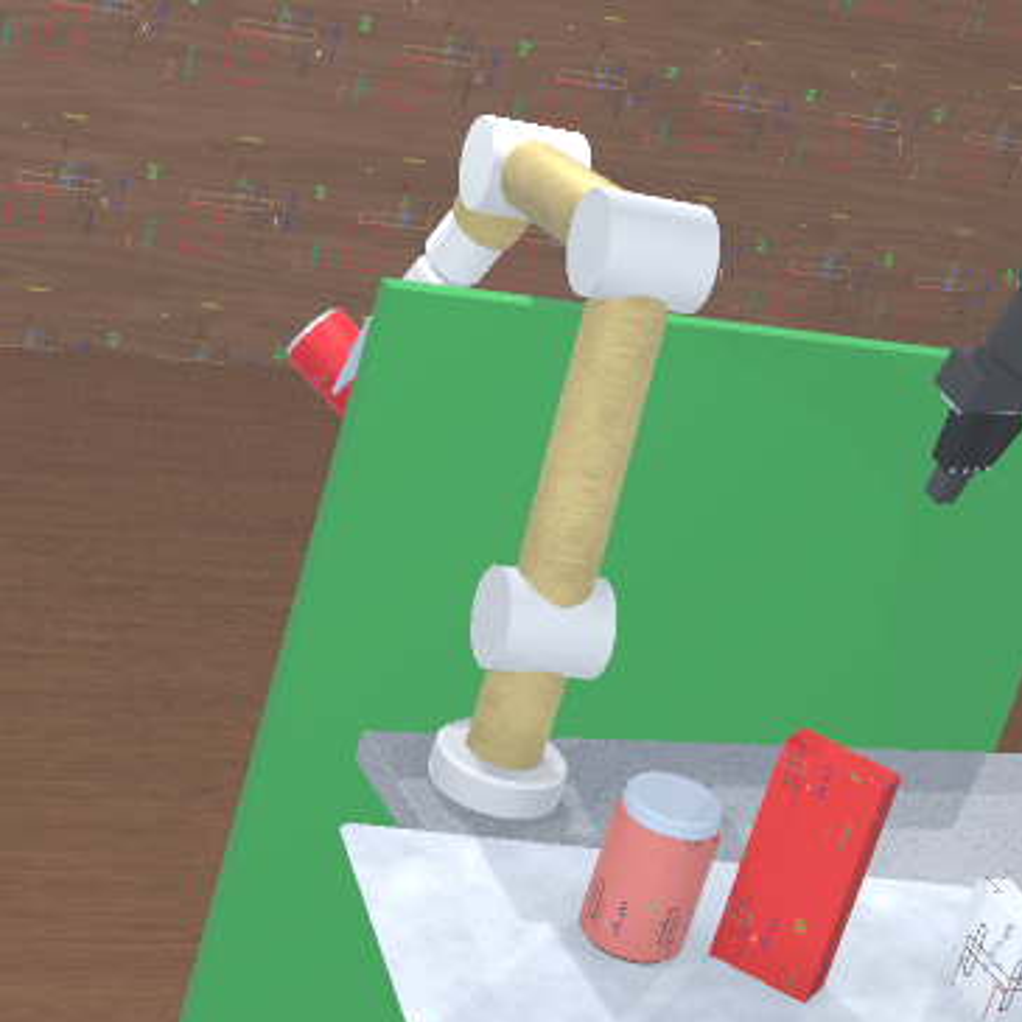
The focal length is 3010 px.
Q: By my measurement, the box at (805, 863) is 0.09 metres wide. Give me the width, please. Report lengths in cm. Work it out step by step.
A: Physical size = 9.0 cm (given)
There's nothing to calculate: the width is 9.0 cm.
